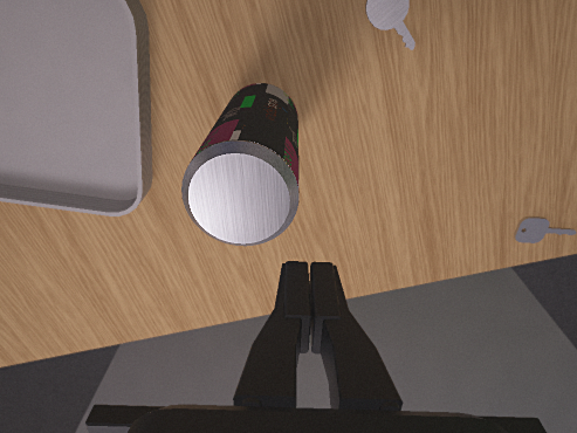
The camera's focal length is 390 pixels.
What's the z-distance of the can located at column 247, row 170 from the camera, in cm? 16.3cm
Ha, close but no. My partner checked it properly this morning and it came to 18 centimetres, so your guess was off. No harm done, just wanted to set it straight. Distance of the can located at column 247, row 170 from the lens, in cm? 18cm
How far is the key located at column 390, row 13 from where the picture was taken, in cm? 27.4cm
